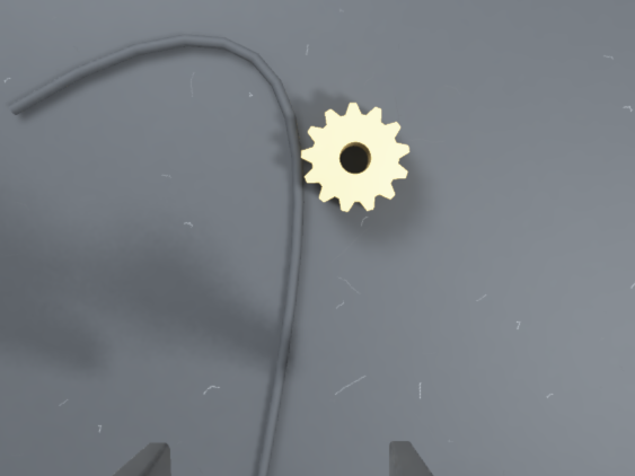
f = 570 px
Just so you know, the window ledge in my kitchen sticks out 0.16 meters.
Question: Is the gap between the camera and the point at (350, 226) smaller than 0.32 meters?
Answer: yep

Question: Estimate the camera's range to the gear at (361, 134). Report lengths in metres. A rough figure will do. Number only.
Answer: 0.2

